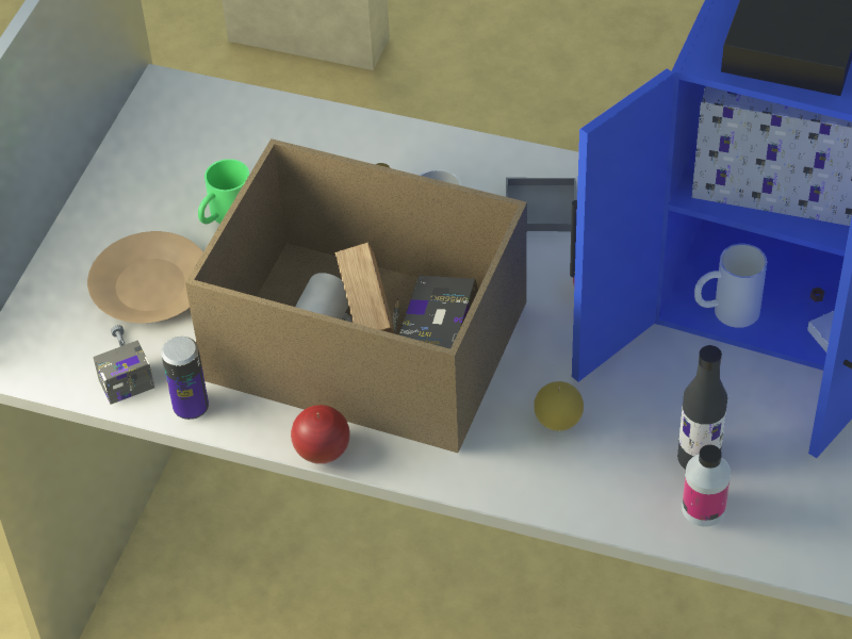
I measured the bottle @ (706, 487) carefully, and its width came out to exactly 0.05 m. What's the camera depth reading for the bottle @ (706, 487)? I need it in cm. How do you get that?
Physical size = 5.0 cm (your figure)
Edges: (685, 482), (727, 488)
Apparent size = sqrt((727 - 685)^2 + (488 - 482)^2) = 42 px
Focal length ≈ 2050 px
Distance = focal length * physical size / apparent size = 2050 * 5.0 / 42 = 244.0 cm
